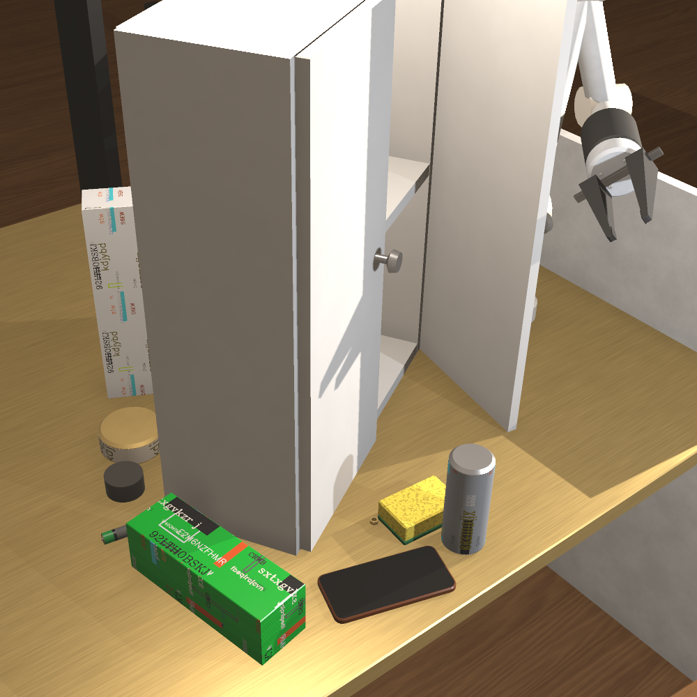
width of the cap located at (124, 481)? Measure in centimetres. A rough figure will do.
The width of the cap located at (124, 481) is 5 cm.
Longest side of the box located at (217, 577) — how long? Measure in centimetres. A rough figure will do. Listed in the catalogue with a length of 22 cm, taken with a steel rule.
The true length of the box located at (217, 577), not its pixel size, is 22 cm.
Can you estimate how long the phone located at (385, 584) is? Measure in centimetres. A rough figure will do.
The longest visible dimension of the phone located at (385, 584) is 15 cm.
